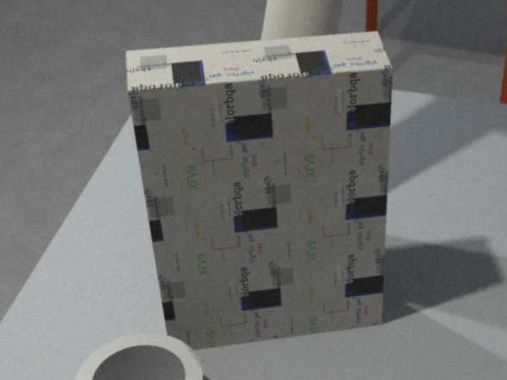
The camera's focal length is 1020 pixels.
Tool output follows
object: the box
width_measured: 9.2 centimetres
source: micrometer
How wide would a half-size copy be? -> 4.6 centimetres
